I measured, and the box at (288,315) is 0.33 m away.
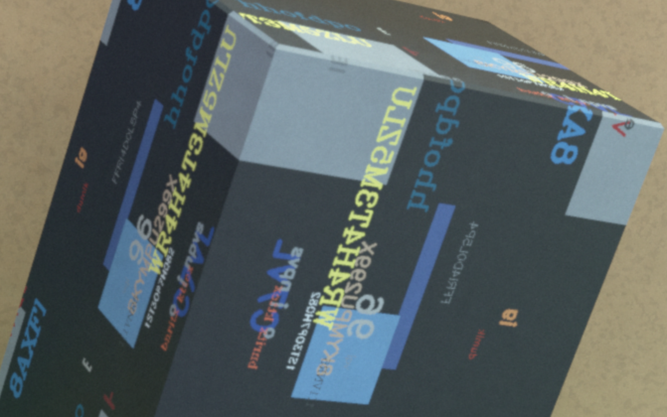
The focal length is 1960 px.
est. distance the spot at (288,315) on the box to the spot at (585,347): 0.133 m
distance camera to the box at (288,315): 0.33 m
